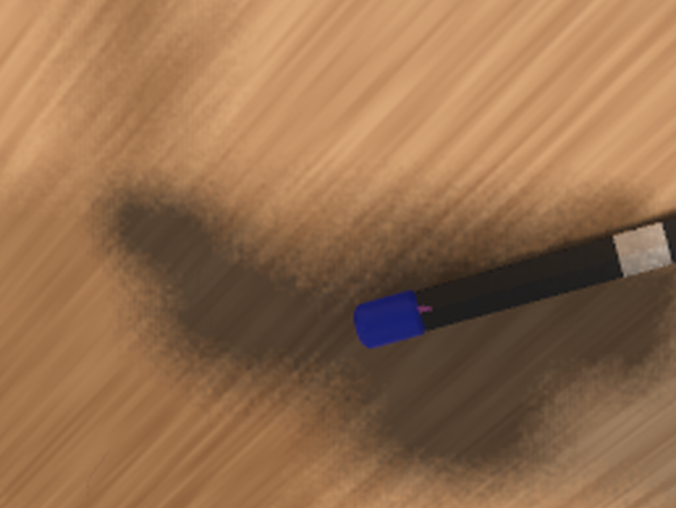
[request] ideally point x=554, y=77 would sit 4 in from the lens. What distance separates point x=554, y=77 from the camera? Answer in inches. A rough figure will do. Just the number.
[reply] 8
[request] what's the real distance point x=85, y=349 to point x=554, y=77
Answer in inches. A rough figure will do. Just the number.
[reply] 4
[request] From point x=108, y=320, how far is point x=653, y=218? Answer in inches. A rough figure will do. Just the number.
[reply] 4
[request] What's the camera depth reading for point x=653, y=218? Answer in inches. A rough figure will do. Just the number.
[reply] 9
